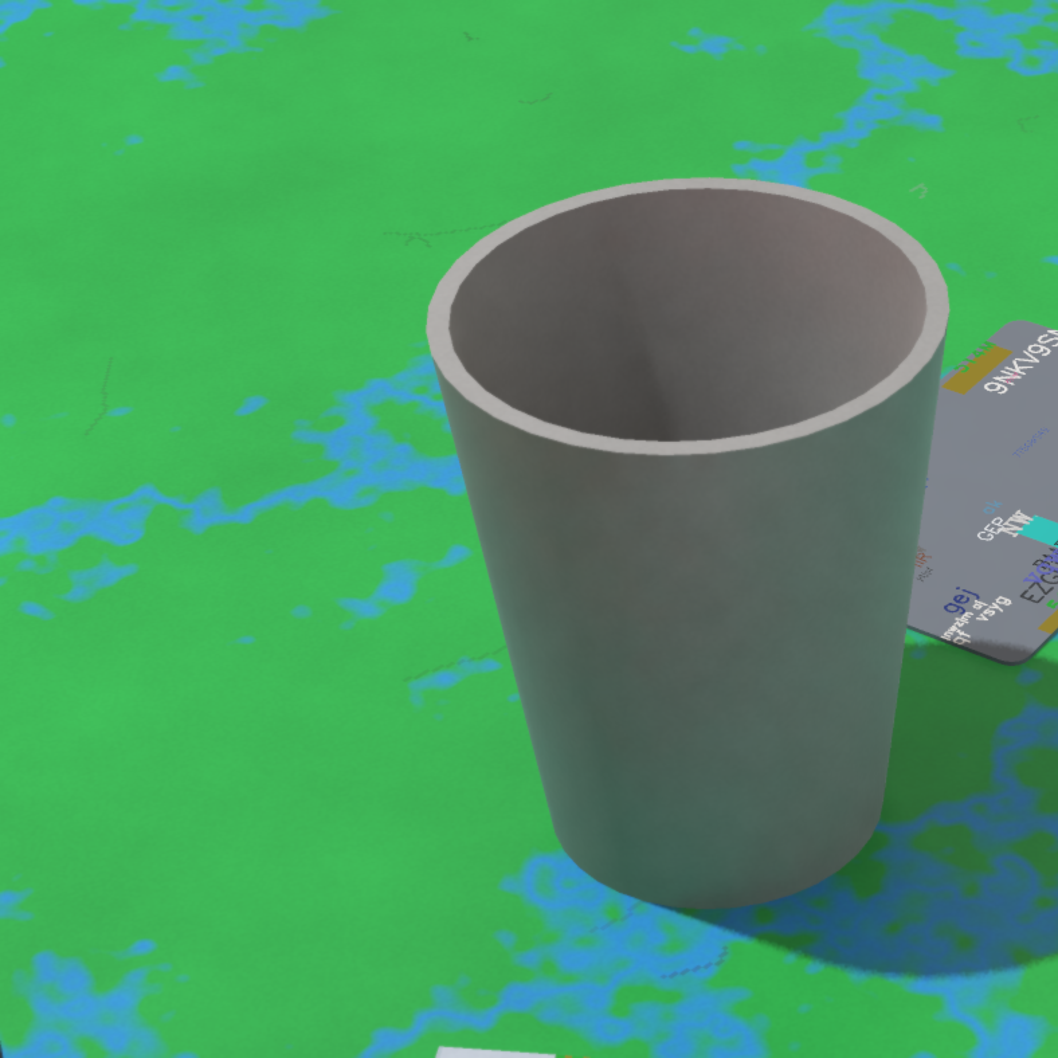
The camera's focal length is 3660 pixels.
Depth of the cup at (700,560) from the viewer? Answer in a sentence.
In camera coordinates, the cup at (700,560) has a depth of 18.7 inches.

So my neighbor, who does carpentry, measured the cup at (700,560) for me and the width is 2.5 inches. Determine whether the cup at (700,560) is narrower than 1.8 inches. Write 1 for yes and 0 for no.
0

